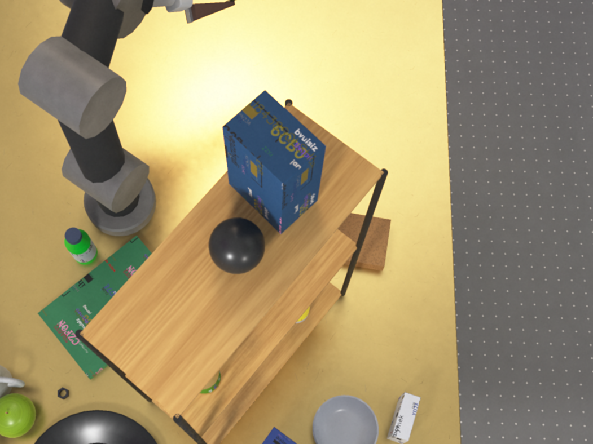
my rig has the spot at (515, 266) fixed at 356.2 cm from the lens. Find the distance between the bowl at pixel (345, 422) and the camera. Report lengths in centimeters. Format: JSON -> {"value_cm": 216.4}
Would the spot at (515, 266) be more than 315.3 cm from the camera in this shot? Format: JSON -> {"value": true}
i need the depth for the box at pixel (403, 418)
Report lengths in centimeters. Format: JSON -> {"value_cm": 207.6}
